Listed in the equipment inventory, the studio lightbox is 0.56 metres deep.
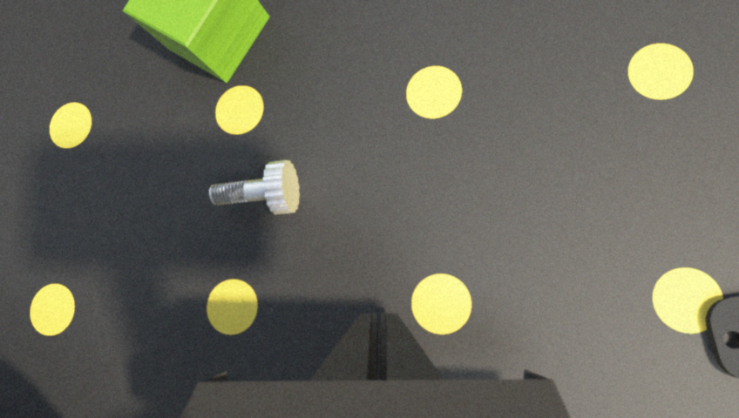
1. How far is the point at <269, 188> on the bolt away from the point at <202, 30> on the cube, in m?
0.05 metres
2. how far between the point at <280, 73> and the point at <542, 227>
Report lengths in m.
0.09 metres
